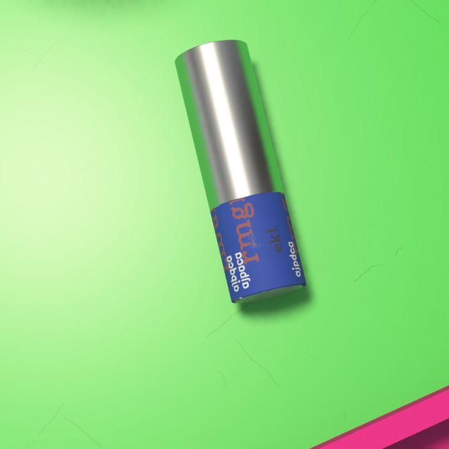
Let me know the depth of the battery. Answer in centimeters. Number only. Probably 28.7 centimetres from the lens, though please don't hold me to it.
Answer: 33.5
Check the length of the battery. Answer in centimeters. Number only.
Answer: 7.1
